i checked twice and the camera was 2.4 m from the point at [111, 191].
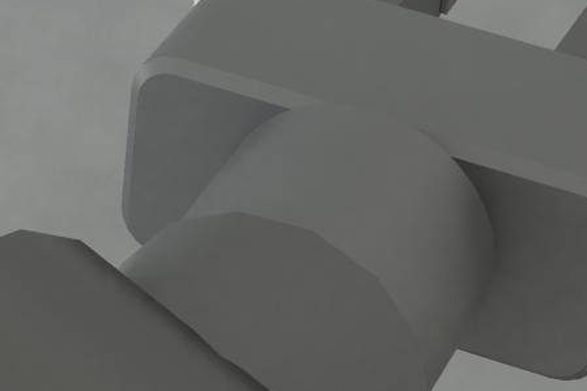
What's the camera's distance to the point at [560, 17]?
2.486 m.
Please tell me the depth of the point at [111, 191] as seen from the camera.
It's 2.4 m away.
